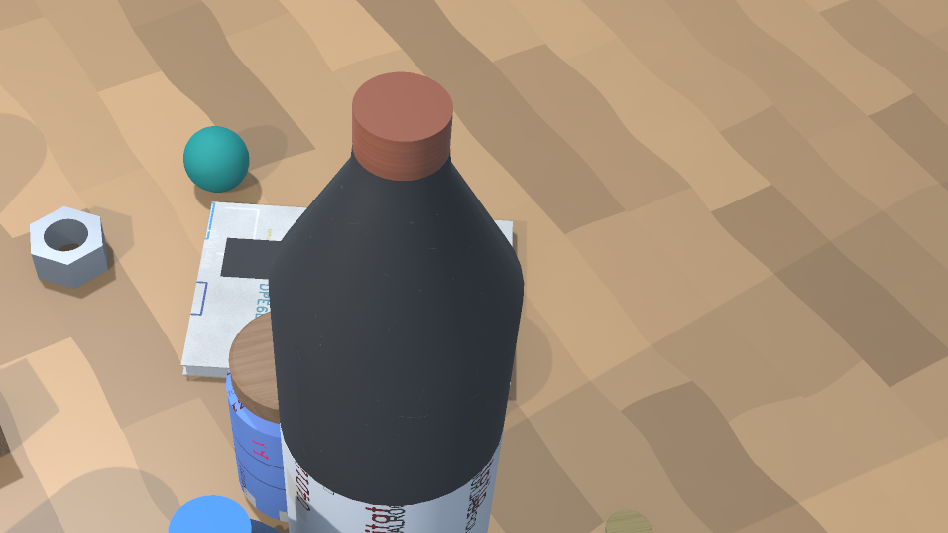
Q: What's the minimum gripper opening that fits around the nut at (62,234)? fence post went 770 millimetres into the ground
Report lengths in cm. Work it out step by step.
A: Depth ≈ 73.8 cm
Endpoints: (30, 251), (105, 244)
Apparent span = √((105 - 30)² + (251 - 244)²) = 75 px
Focal length ≈ 1340 px
True span = depth × apparent span / focal length = 73.8 × 75 / 1340 = 4.1 cm
